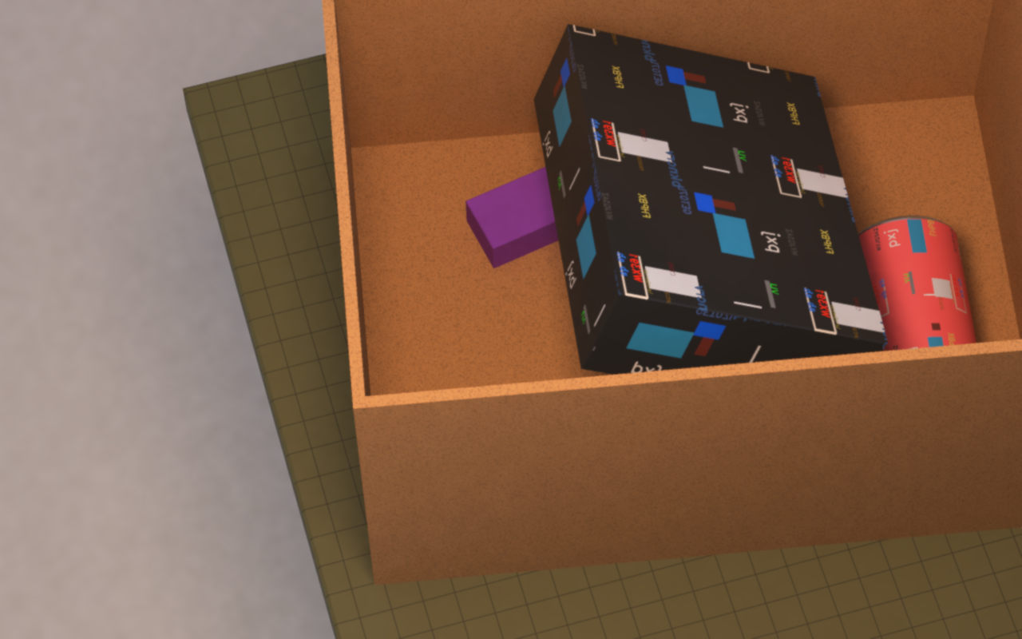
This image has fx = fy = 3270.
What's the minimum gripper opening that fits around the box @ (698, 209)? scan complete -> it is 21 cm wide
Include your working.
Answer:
True span = 21.0 cm (as stated)
No estimate is needed, so the answer is 21.0 cm.
